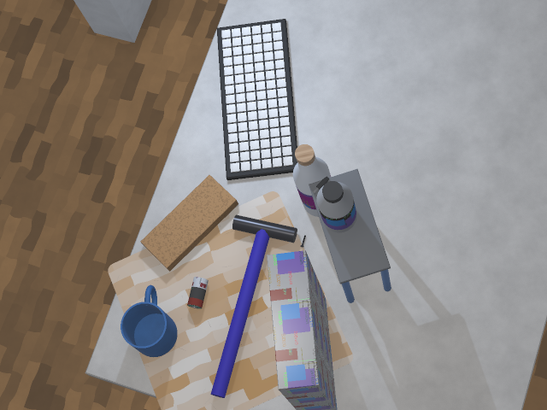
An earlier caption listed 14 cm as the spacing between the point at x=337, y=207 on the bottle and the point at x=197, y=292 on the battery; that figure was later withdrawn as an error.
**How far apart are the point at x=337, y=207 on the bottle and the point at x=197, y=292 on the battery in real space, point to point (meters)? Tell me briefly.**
Just about 0.37 m.

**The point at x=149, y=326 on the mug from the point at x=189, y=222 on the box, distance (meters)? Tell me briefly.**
Just about 0.19 m.

